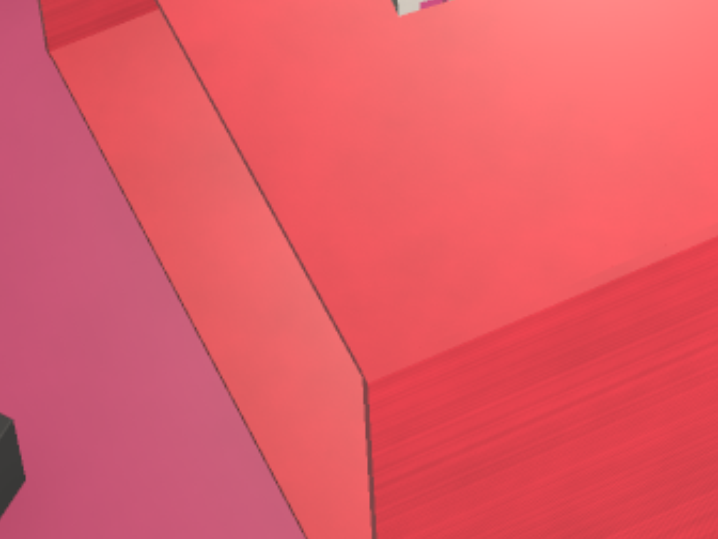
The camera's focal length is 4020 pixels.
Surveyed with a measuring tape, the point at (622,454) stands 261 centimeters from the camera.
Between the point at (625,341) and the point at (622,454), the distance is 14 centimeters.
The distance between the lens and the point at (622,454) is 261 centimeters.
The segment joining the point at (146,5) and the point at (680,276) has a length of 70 centimeters.
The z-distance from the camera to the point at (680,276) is 245 centimeters.
